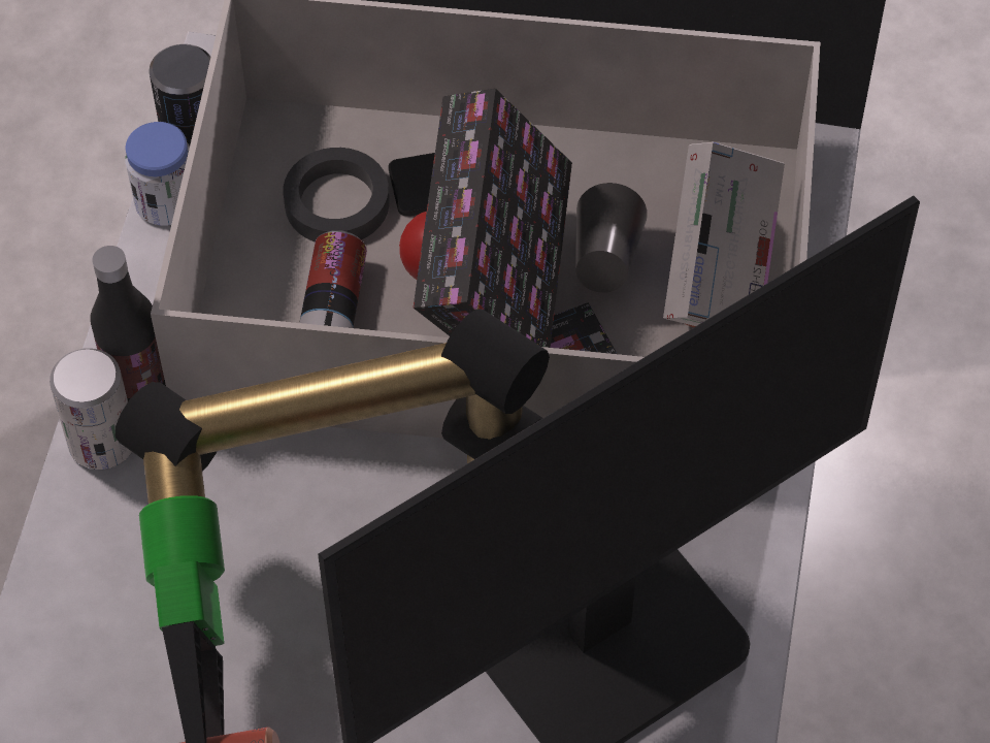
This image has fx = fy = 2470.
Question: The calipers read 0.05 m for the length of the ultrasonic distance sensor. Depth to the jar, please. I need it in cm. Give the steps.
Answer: Physical span ≈ 10.3 cm
Endpoints: (141, 216), (163, 122)
Span in pixels = √((163 − 141)² + (216 − 122)²) = 97 px
Depth = focal length × physical span / span in pixels = 2470 × 10.3 / 97 = 262.3 cm
